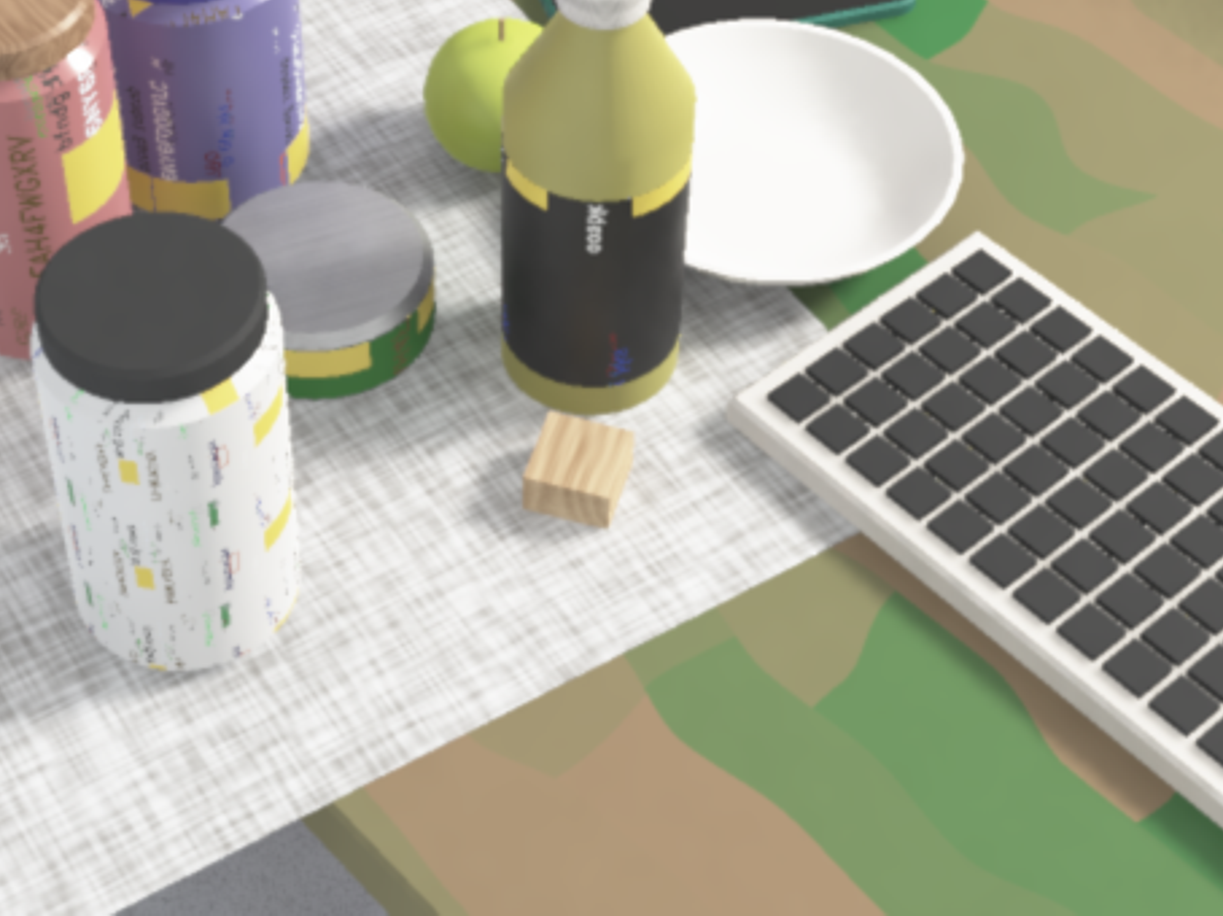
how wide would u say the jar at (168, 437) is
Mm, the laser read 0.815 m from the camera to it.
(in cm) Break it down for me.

Depth = 81.5 cm (as stated)
Edge pixels: (49, 457), (286, 423)
Apparent span = √((286 - 49)² + (457 - 423)²) = 239 px
Focal length ≈ 2670 px
Physical span = depth · apparent span / focal length = 81.5 · 239 / 2670 = 7.3 cm
